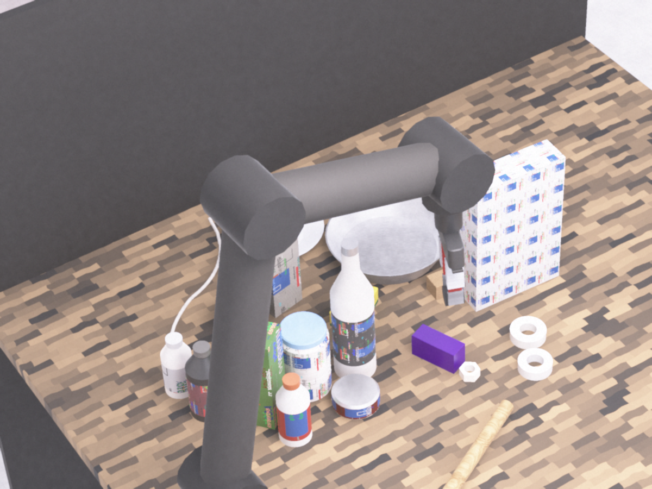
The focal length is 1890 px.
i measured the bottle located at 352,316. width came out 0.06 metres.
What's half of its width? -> 0.03 metres
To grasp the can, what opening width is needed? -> 0.07 metres
